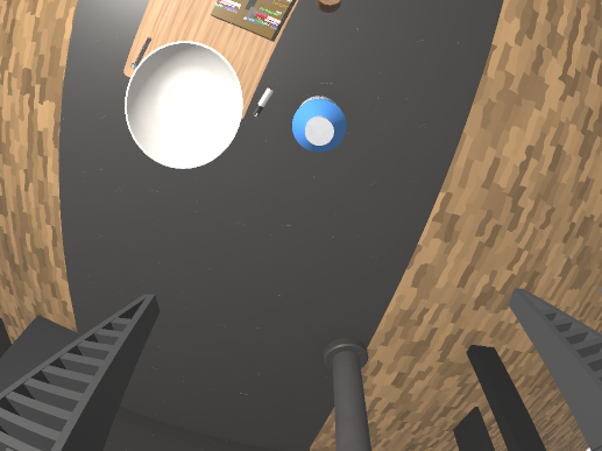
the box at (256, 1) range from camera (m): 0.373
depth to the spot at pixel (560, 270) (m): 1.382
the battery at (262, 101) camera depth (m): 0.448
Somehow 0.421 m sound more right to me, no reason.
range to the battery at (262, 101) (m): 0.448
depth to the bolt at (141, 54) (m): 0.421
